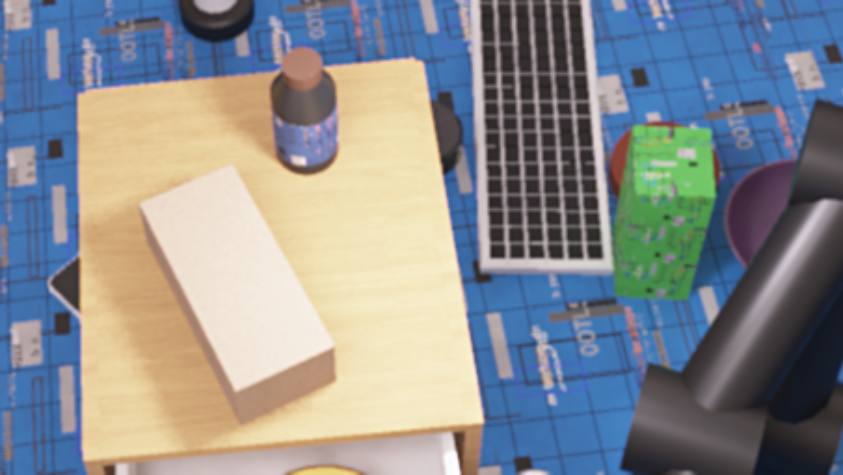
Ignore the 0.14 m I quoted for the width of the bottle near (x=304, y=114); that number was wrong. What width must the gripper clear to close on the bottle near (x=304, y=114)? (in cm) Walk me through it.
Distance from the camera ≈ 130.6 cm
Endpoints: (272, 111), (337, 111)
Span in the image = 337 − 272 = 65 px
Focal length ≈ 1740 px
True span = distance from the camera × span in the image ÷ focal length = 130.6 × 65 ÷ 1740 = 4.9 cm
